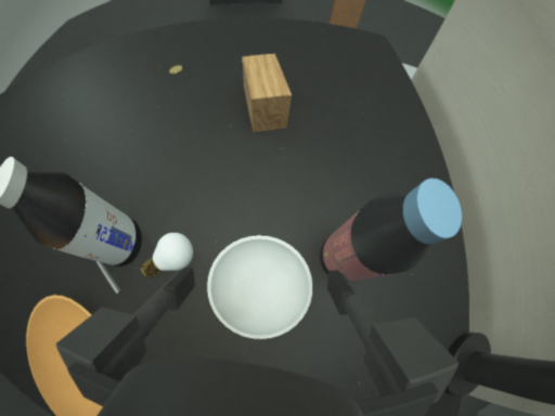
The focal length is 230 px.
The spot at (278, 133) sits 279 millimeters from the camera.
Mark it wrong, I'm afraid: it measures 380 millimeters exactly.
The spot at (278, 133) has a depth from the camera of 380 millimeters.
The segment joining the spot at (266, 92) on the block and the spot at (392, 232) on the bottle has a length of 265 millimeters.
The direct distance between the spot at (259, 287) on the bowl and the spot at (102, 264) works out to 249 millimeters.
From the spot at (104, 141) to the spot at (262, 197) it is 351 millimeters.
